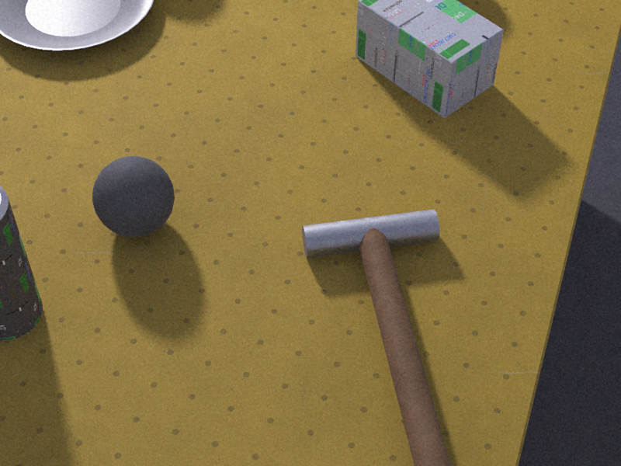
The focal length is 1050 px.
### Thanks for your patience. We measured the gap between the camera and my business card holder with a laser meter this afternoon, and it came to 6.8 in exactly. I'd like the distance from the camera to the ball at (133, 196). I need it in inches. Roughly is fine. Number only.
33

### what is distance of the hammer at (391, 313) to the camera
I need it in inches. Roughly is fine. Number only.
32

